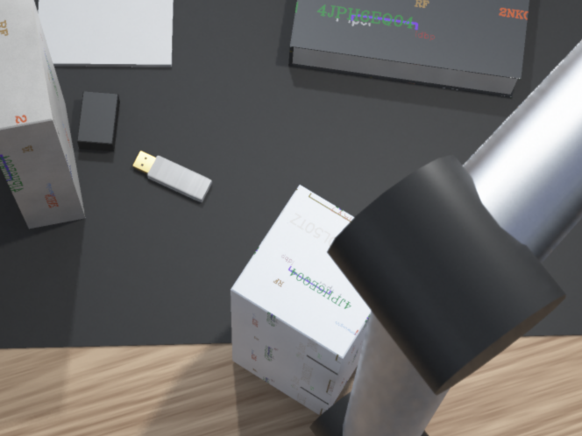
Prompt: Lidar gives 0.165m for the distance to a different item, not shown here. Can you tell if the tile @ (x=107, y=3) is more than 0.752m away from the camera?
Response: Yes.

